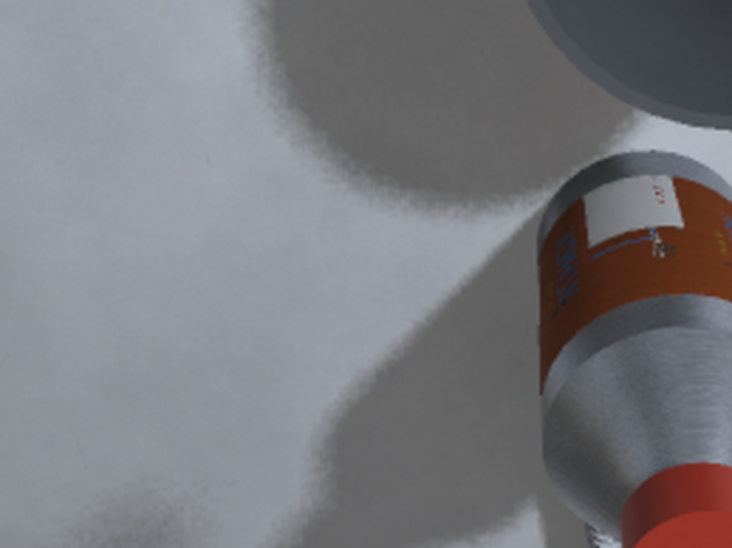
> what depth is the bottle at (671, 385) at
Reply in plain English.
225 millimeters from the camera.
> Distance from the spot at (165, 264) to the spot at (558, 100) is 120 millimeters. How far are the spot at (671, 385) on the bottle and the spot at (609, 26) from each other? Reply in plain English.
Straight line: 72 millimeters.
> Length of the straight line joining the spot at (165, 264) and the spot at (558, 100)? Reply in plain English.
120 millimeters
